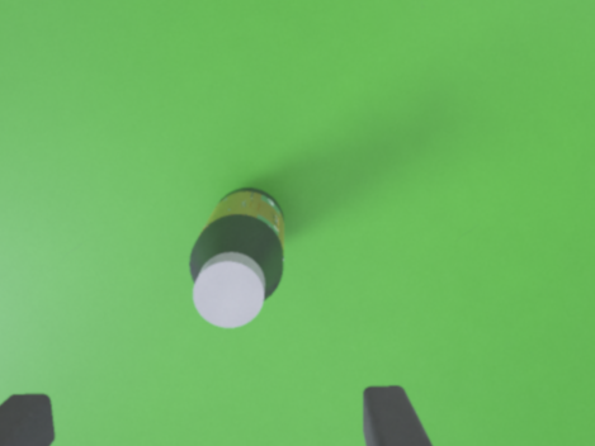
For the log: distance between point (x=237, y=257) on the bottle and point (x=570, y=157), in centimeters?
24.2 cm.
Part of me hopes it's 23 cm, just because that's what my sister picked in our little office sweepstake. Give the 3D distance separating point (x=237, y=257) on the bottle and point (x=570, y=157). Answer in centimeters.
24.2 cm.
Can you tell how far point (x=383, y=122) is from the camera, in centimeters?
33.6 cm.
